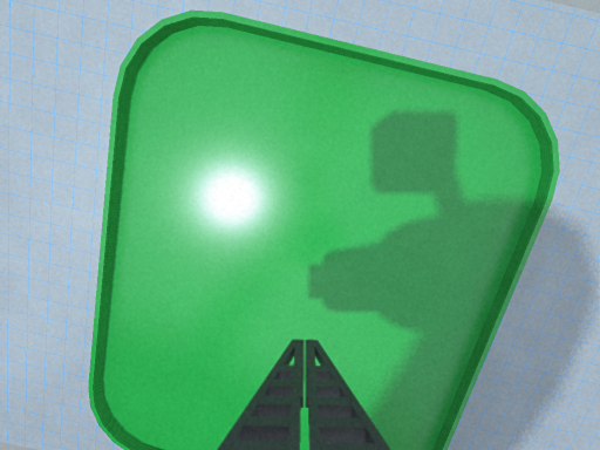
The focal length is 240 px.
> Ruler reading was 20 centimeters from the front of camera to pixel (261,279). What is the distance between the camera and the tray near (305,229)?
around 19.2 centimeters
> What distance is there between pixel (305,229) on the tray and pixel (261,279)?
around 5.5 centimeters
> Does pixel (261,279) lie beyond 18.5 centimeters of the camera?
yep
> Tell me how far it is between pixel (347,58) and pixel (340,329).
around 20.8 centimeters
